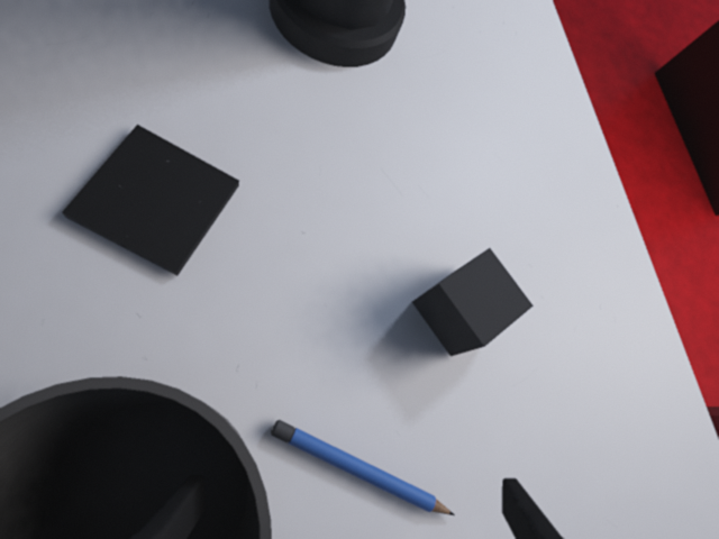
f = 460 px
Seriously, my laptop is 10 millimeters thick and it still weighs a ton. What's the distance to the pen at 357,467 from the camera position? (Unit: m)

0.218 meters.

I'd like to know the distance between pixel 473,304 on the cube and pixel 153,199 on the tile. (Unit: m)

0.171 meters.

